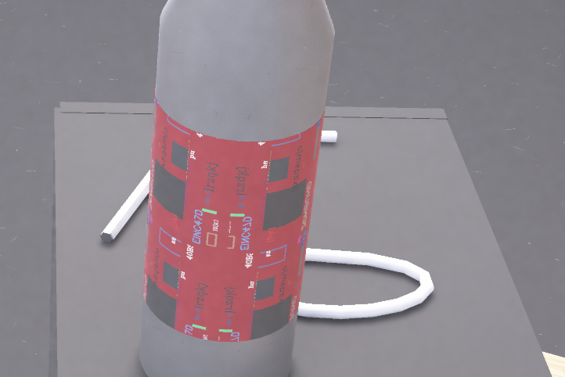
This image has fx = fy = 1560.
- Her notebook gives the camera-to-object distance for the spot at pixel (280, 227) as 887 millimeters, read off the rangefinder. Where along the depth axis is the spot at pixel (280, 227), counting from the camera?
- 887 millimeters.
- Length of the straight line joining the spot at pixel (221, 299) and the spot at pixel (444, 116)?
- 417 millimeters
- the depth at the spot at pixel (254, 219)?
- The camera is 875 millimeters from the spot at pixel (254, 219).
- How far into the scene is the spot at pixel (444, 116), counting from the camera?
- The depth is 1266 millimeters.
